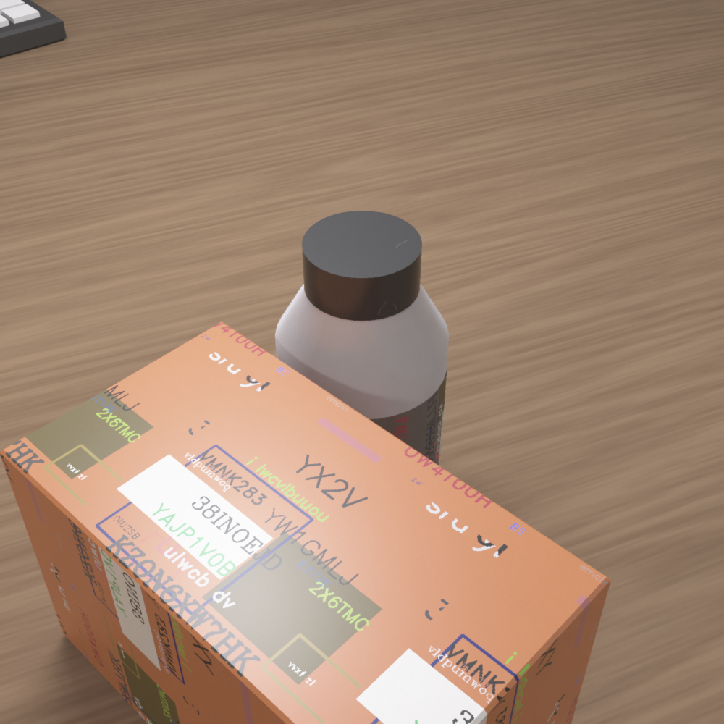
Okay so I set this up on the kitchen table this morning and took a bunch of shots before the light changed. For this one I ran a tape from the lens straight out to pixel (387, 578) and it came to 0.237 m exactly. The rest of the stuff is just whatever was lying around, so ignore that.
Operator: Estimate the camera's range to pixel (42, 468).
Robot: 0.265 m from the camera.
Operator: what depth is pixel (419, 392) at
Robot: Depth: 0.31 m.
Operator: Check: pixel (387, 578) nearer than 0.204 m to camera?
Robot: no
